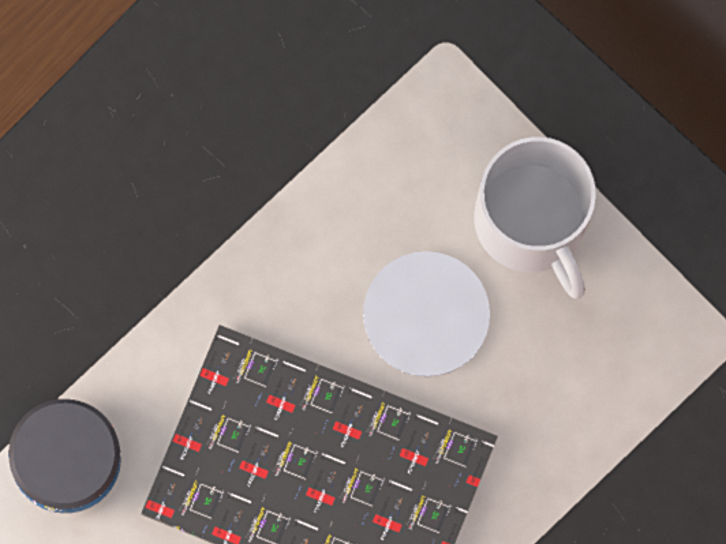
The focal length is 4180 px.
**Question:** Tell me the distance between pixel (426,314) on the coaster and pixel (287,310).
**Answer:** 0.11m.

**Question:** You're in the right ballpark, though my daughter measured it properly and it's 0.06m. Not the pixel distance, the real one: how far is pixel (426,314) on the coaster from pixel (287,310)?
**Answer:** 0.06m.

